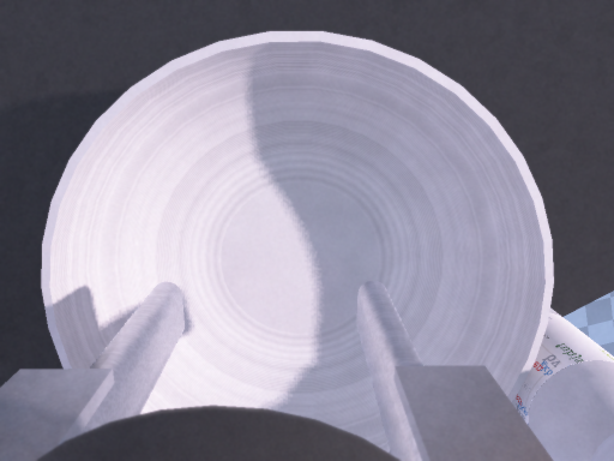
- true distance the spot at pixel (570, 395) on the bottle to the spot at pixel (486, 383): 8.4 centimetres
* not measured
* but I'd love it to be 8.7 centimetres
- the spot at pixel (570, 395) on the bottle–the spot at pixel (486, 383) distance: 8.4 centimetres
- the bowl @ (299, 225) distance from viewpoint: 20.2 centimetres
